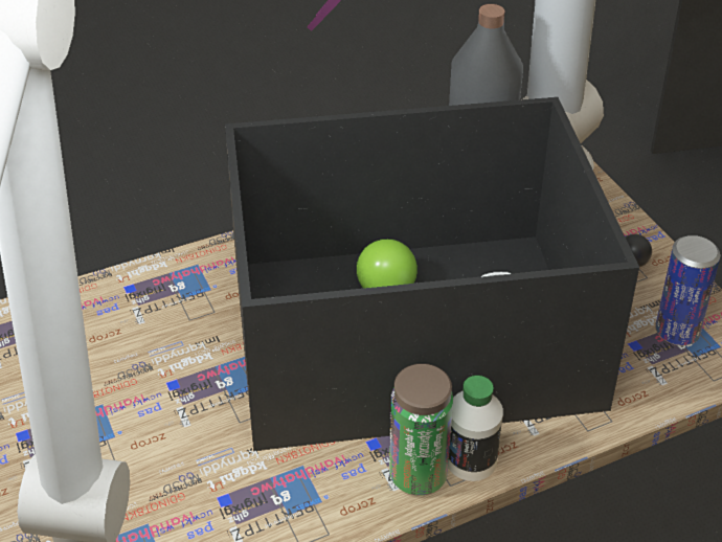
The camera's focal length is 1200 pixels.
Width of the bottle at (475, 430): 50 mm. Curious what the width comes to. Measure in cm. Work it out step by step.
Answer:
Actual size ≈ 5.0 cm (from the question)
Answer: 5.0 cm
